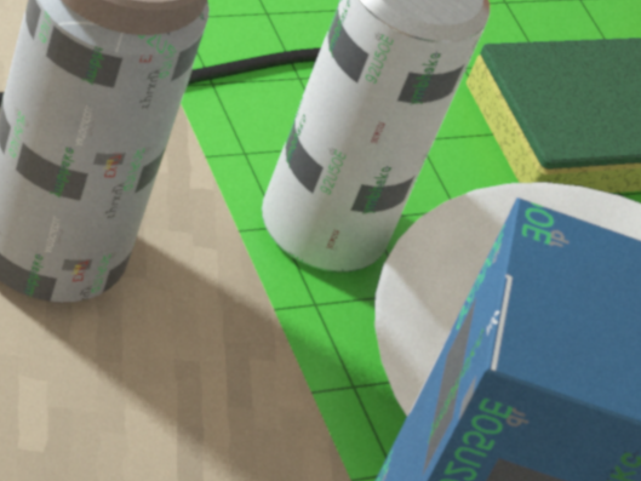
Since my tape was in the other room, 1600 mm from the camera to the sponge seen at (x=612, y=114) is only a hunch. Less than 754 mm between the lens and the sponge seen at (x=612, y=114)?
no
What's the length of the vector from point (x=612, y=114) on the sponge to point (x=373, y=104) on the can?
181 mm
